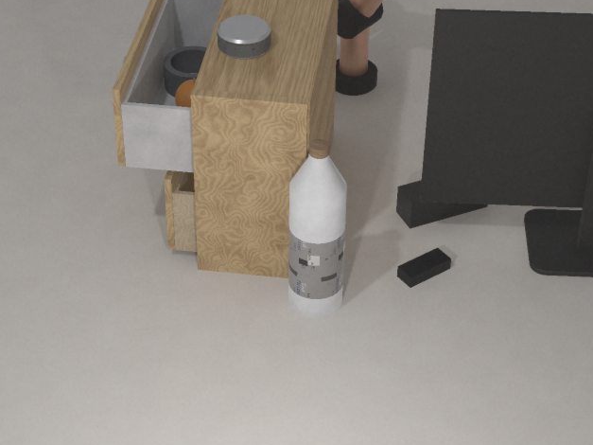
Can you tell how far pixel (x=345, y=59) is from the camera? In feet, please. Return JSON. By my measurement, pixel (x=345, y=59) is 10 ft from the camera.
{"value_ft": 10}
